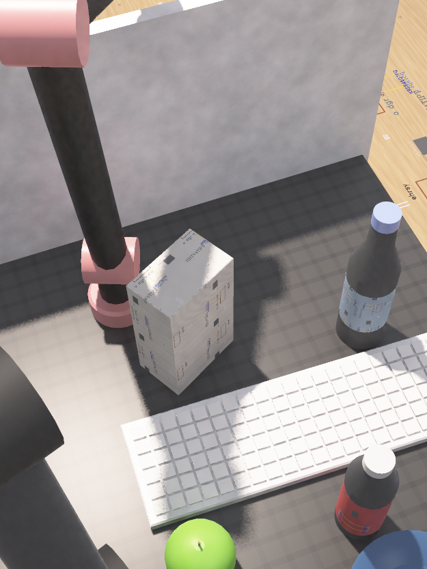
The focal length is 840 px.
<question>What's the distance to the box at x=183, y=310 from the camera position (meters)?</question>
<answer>0.9 m</answer>
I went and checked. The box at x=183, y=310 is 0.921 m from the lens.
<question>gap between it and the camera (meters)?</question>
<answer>0.921 m</answer>
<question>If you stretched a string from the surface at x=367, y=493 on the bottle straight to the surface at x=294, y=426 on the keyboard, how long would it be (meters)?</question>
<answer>0.176 m</answer>
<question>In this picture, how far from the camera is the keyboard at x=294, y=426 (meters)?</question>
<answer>1.008 m</answer>
